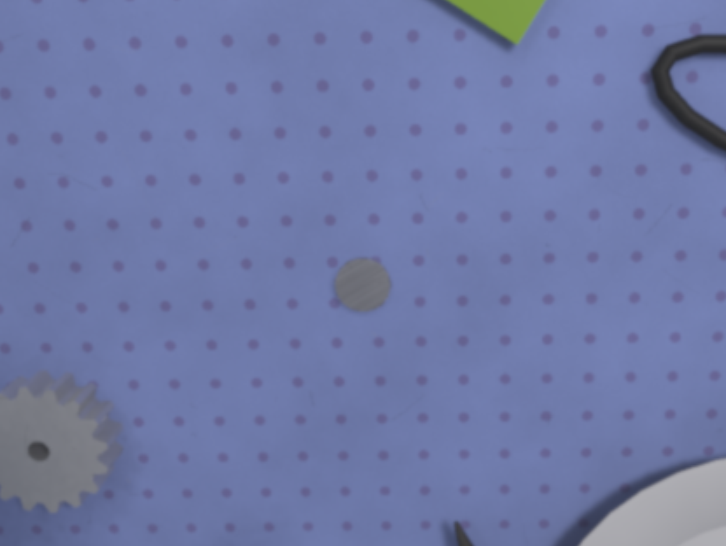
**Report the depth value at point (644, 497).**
About 27.1 cm.

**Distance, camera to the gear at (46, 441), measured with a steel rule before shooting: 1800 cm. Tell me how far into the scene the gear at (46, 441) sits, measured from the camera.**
I think there's been a mix-up: it looks like 28.4 cm, not 1800 cm.

